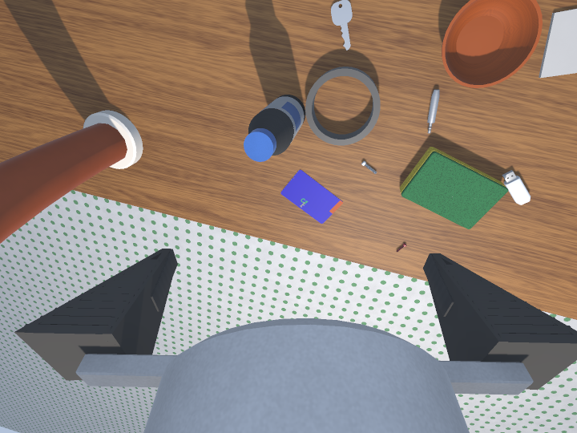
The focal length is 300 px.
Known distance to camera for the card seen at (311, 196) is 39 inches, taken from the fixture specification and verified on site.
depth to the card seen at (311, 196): 39 inches
